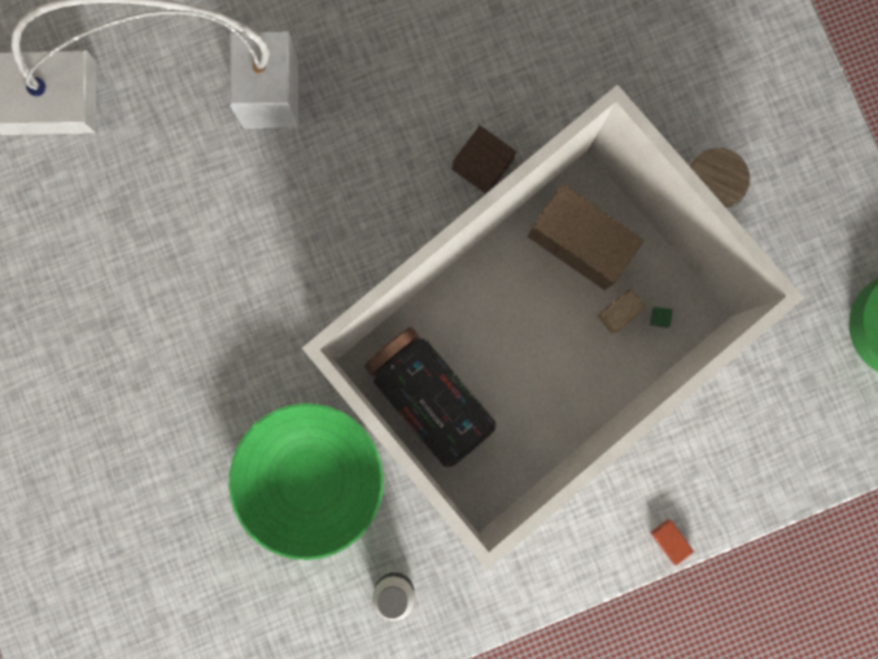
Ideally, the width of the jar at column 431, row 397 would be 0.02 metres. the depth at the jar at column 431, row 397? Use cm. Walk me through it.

Physical span ≈ 6.8 cm
Edges: (404, 418), (455, 375)
Apparent span = √((455 − 404)² + (418 − 375)²) = 67 px
Focal length ≈ 1310 px
Distance from the camera = focal length × physical span ÷ apparent span = 1310 × 6.8 ÷ 67 = 133.0 cm
